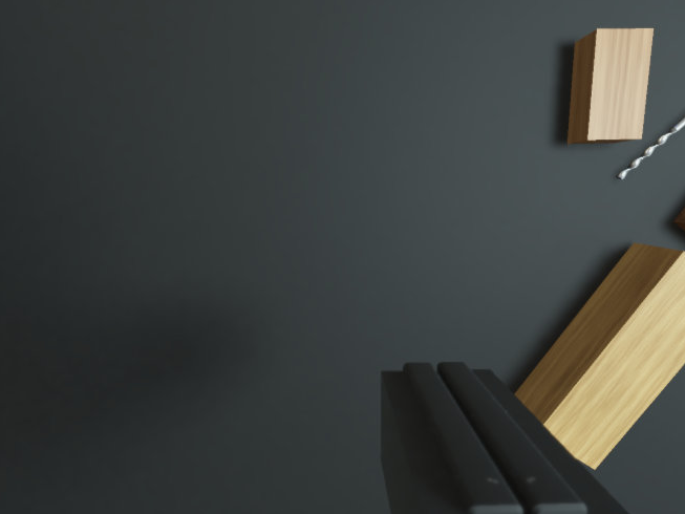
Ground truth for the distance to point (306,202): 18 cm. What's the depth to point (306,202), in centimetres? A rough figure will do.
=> 18
